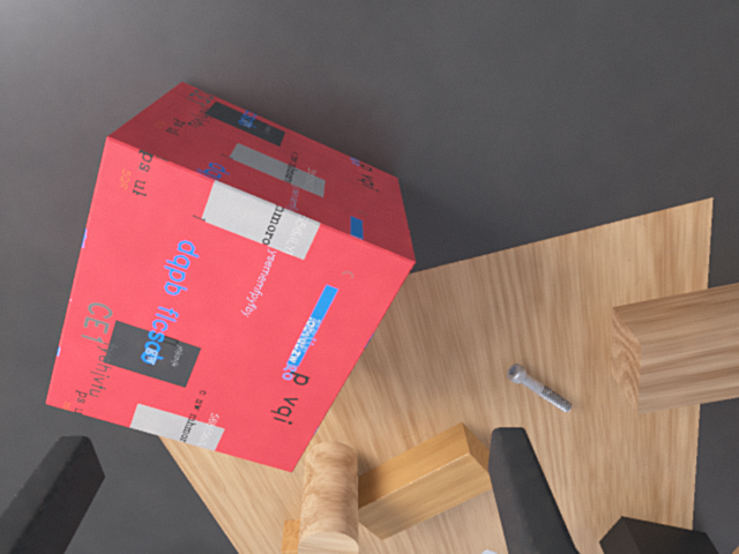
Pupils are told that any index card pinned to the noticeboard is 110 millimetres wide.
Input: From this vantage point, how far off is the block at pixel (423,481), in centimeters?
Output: 37.6 centimetres
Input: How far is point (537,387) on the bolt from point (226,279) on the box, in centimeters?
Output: 23.8 centimetres
